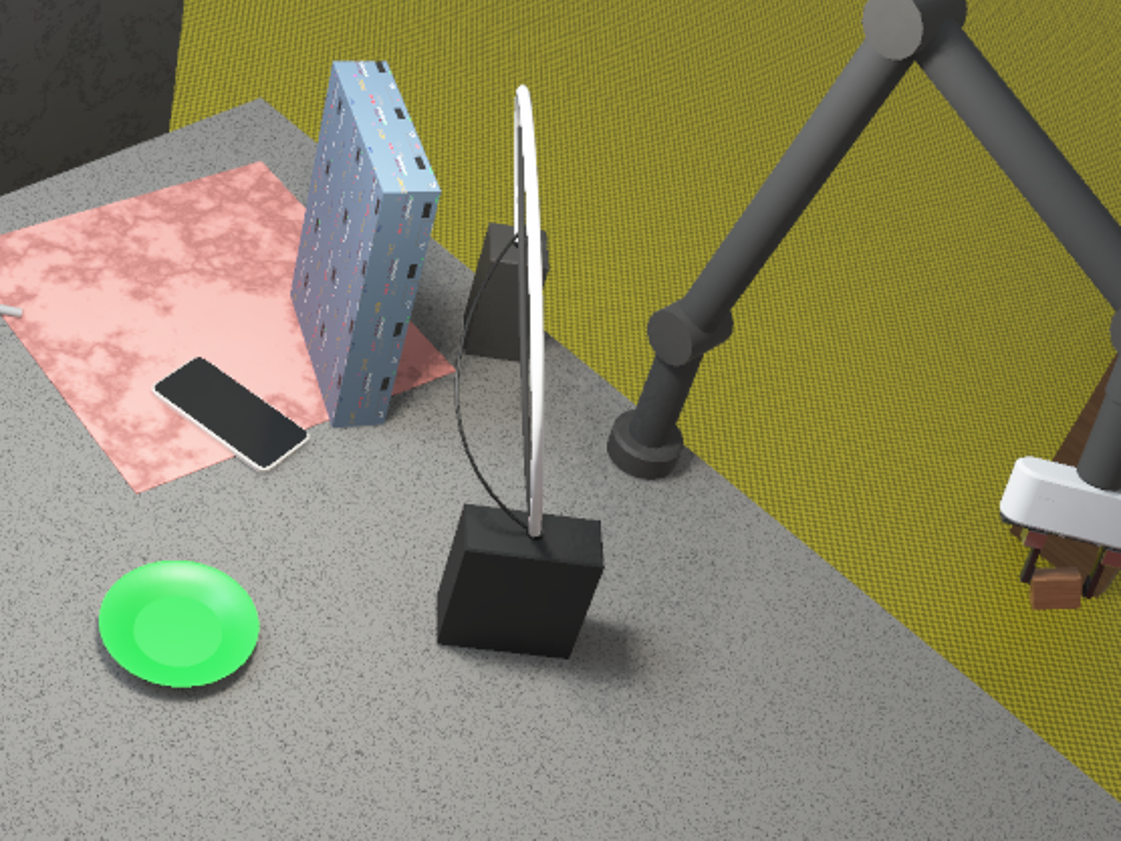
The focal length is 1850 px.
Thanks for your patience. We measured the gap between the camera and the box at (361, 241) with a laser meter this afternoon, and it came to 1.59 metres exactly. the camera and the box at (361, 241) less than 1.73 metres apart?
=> Yes.
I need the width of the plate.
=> ~0.13 metres.
